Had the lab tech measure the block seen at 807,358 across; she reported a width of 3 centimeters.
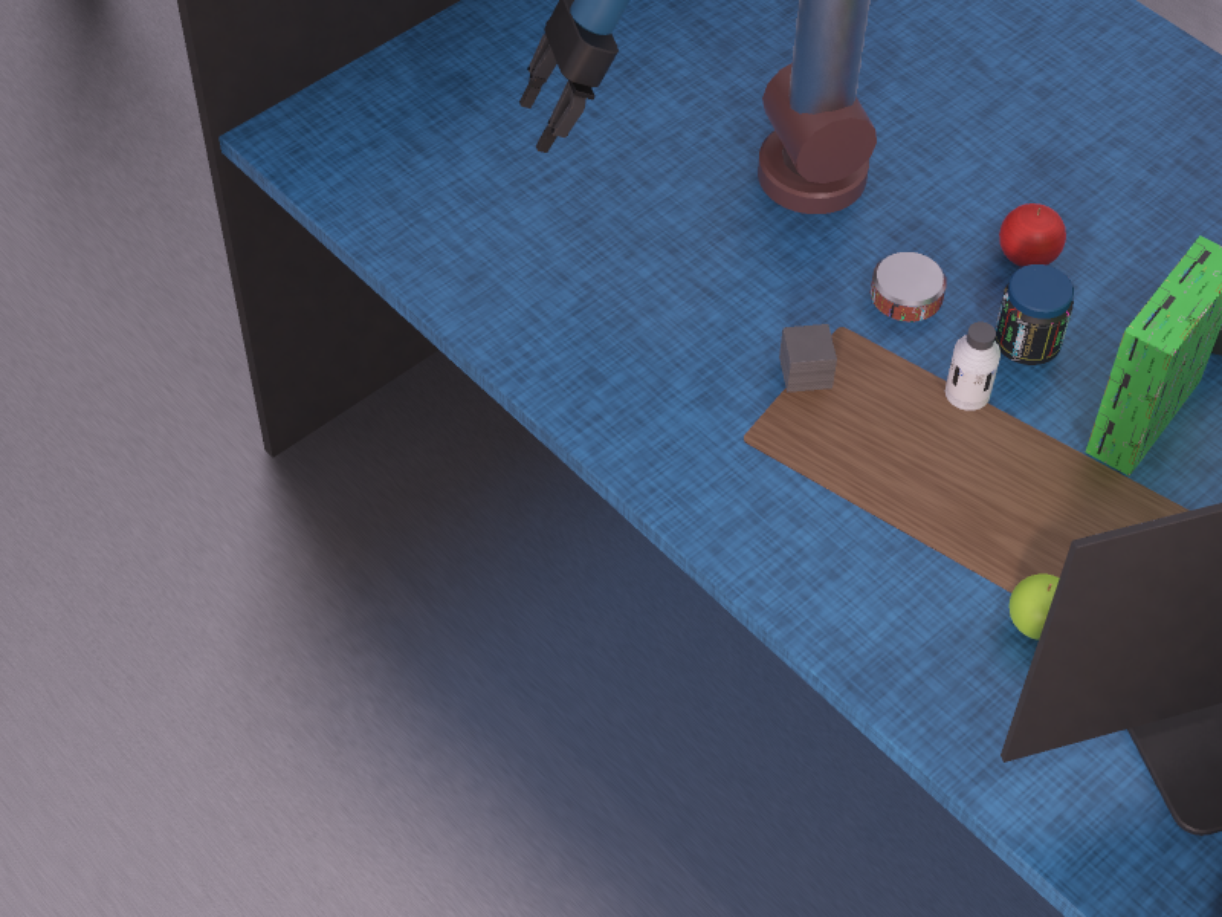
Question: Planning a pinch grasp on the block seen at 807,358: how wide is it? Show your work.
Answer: Physical span = 3.0 cm (from the question)
Answer: 3.0 cm
